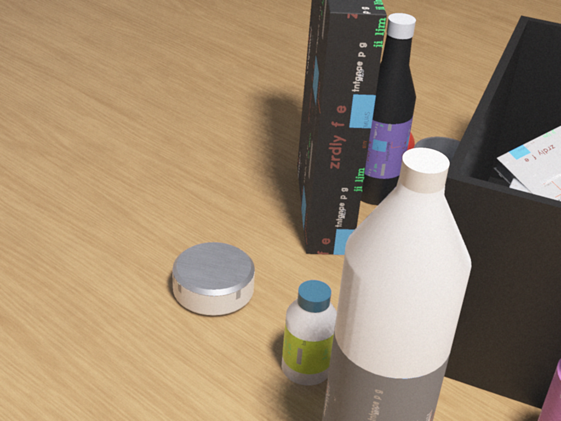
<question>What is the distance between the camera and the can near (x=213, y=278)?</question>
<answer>~865 millimeters</answer>
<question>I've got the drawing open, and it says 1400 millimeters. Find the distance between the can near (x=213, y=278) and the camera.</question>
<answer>1400 millimeters</answer>
